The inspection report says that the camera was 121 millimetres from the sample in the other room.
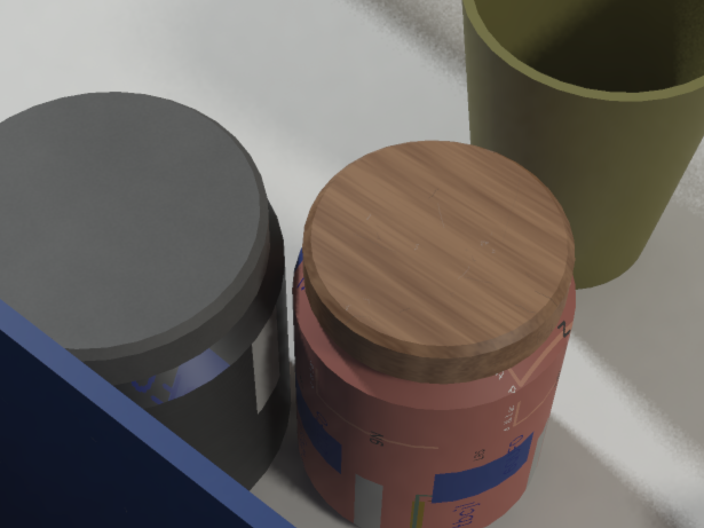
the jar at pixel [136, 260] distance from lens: 333 millimetres
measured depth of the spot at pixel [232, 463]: 376 millimetres
